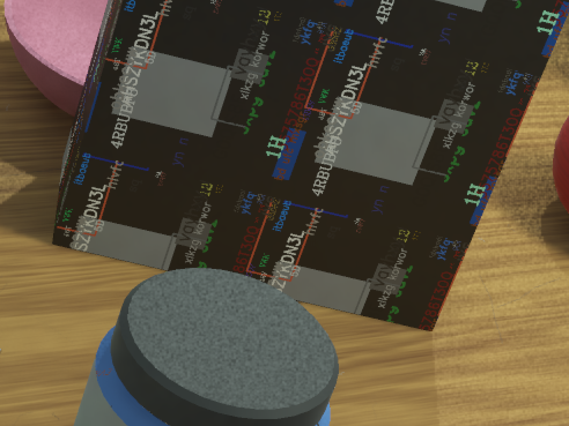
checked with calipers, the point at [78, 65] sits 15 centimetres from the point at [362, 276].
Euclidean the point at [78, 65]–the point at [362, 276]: 15 centimetres
